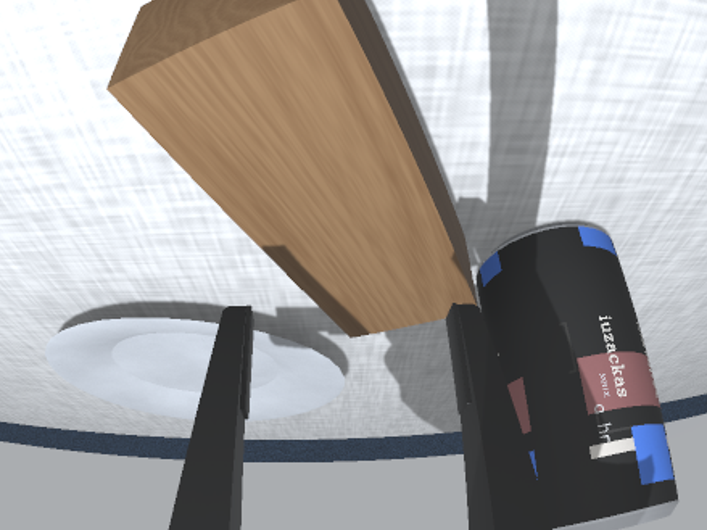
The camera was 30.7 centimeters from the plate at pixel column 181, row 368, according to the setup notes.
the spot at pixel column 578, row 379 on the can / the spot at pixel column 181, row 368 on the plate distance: 22.8 centimeters
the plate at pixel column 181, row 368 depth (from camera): 30.7 centimeters
